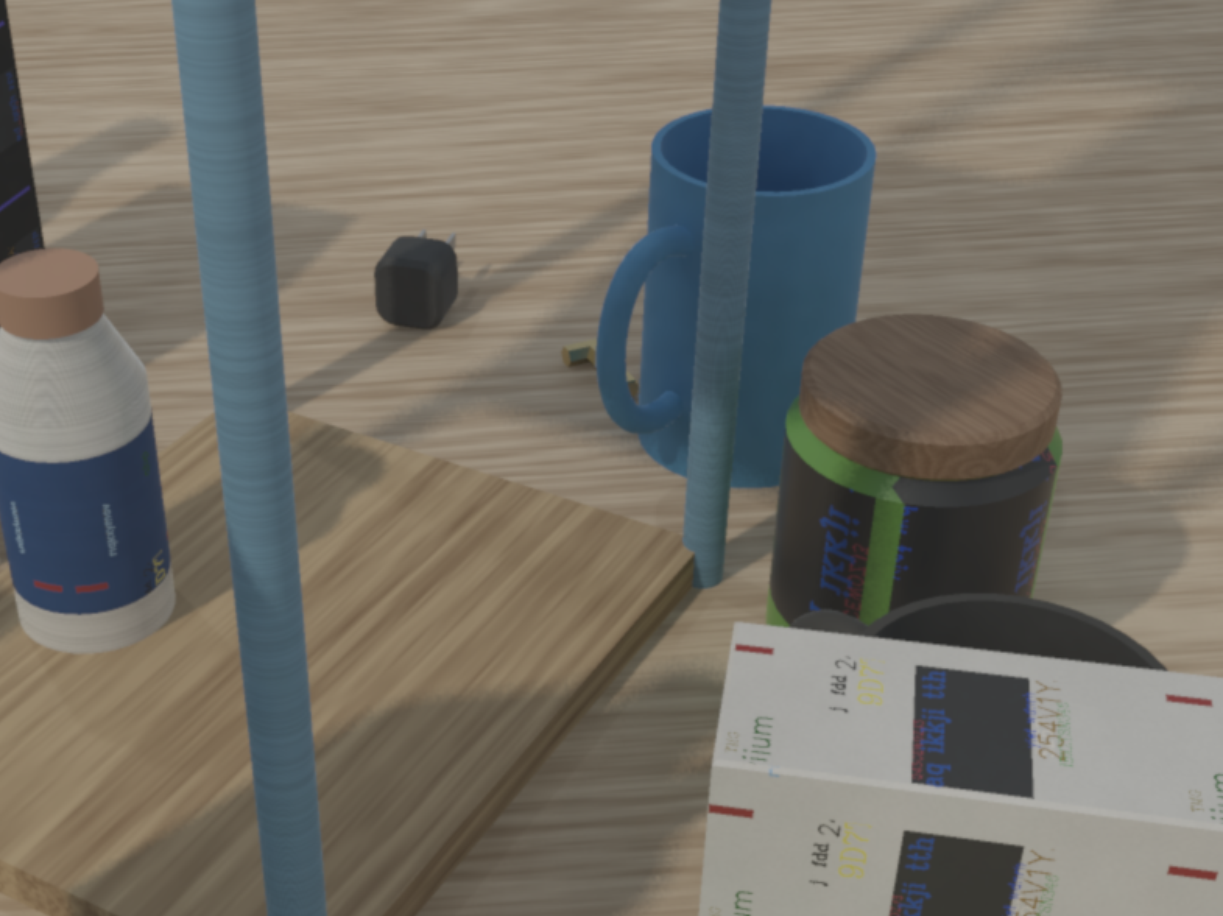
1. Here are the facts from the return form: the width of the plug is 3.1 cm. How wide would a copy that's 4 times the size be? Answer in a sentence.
That would be 12.4 cm.
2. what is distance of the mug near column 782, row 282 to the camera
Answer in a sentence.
It's 58.8 cm away.
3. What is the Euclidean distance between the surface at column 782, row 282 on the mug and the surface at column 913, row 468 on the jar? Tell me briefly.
Straight line: 11.7 cm.
